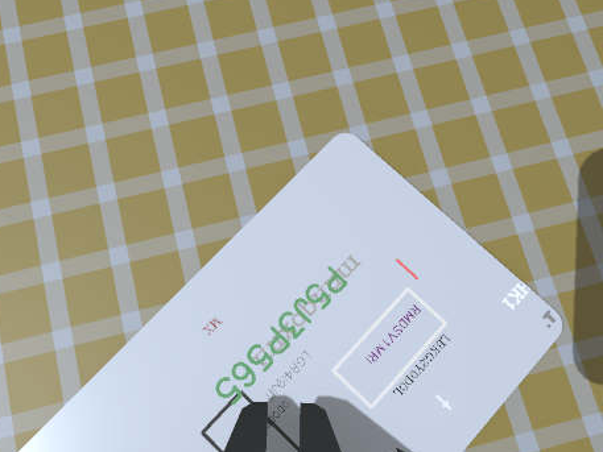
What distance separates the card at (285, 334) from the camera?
4 in.
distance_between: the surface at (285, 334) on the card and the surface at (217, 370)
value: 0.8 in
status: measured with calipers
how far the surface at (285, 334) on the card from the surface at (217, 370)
0.8 in.
